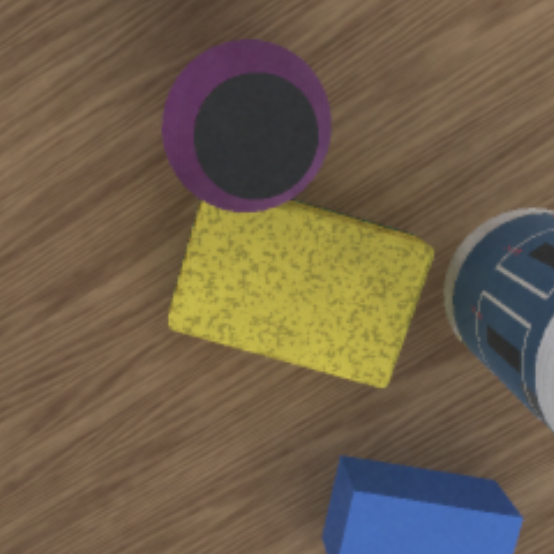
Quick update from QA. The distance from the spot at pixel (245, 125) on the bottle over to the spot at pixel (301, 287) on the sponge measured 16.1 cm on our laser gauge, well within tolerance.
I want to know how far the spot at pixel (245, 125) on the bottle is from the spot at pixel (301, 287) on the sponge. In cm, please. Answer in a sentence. The direct distance between the spot at pixel (245, 125) on the bottle and the spot at pixel (301, 287) on the sponge works out to 16.1 cm.
